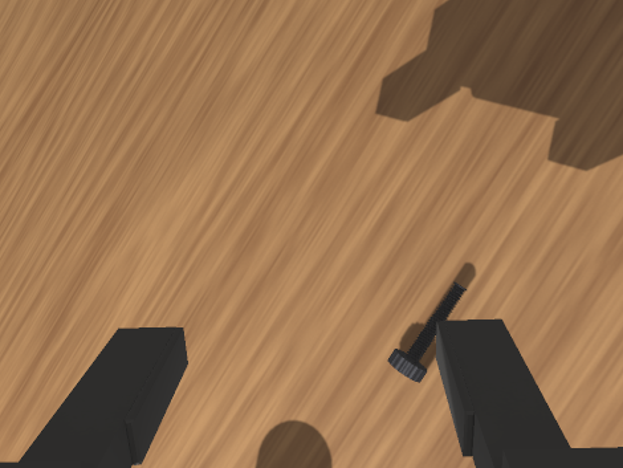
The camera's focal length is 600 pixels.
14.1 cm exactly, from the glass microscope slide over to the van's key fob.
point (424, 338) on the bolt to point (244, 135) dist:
13.1 cm.
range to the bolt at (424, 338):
21.4 cm.
